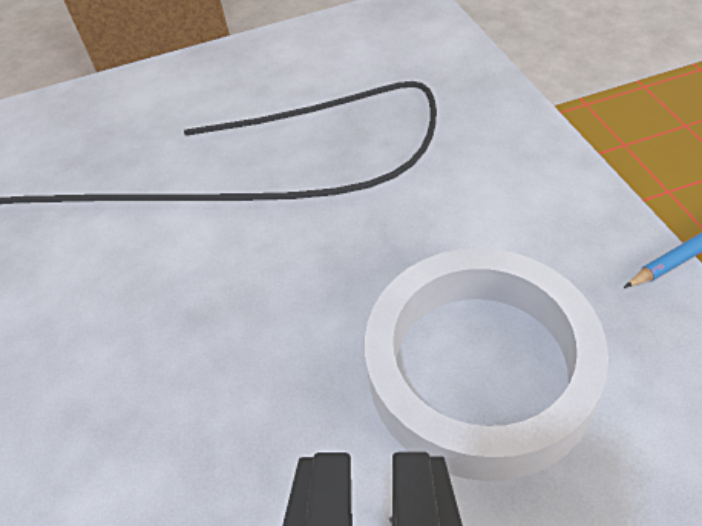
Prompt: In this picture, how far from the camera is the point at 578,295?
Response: 29.3cm

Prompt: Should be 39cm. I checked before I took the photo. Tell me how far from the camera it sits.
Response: 39cm

